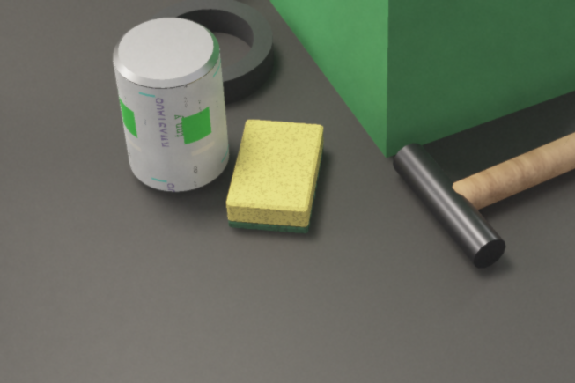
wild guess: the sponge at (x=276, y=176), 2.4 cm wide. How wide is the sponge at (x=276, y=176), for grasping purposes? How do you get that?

Distance ~ 107.7 cm
Opposite edges: (235, 168), (316, 183)
Apparent size = sqrt((316 - 235)**2 + (183 - 168)**2) = 82 px
Focal length ~ 1500 px
Physical size = distance * apparent size / focal length = 107.7 * 82 / 1500 = 5.9 cm
